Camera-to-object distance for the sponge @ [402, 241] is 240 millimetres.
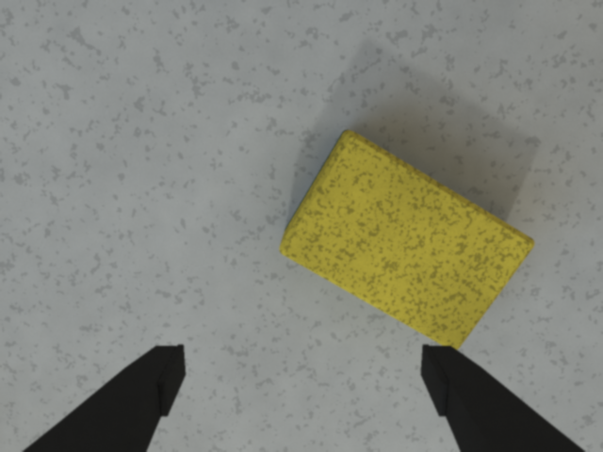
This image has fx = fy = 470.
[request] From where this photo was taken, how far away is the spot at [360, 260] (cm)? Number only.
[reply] 24.3
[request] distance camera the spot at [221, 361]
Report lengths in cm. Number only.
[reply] 30.8
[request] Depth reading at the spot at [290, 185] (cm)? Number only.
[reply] 28
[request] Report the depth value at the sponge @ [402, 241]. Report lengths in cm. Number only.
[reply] 24
